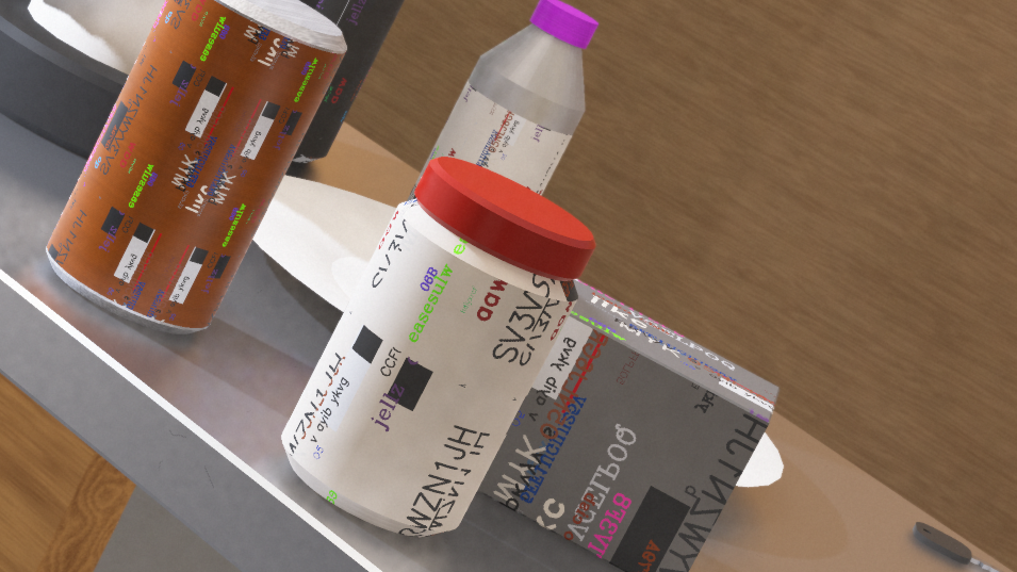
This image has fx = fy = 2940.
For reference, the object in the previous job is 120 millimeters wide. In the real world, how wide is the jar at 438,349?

~65 millimeters

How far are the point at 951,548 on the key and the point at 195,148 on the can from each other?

~462 millimeters

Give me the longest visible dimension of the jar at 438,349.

~122 millimeters

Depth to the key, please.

~1312 millimeters

